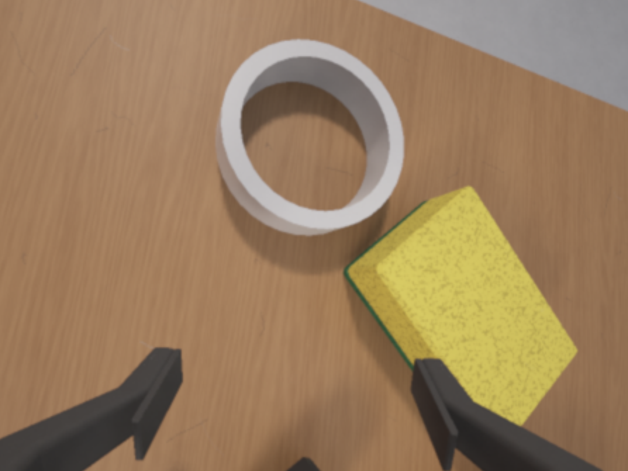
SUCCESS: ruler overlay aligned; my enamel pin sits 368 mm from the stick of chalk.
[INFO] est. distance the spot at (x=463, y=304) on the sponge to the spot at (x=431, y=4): 1408 mm
